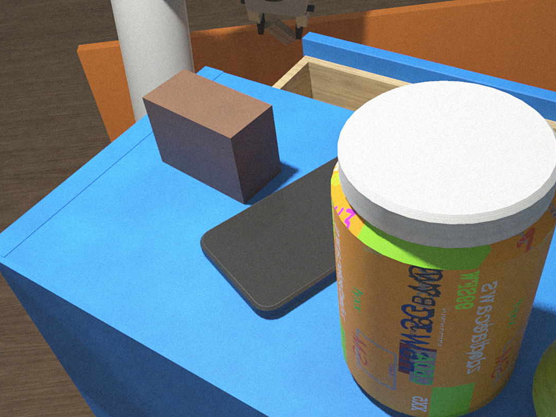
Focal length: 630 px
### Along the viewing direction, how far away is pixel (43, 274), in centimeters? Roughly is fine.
Approx. 36 cm

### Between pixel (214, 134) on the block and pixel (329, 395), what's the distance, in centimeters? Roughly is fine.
Approx. 16 cm

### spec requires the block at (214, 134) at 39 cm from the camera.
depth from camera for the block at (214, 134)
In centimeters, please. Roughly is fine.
Approx. 36 cm

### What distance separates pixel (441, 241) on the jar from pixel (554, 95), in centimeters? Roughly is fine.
Approx. 32 cm

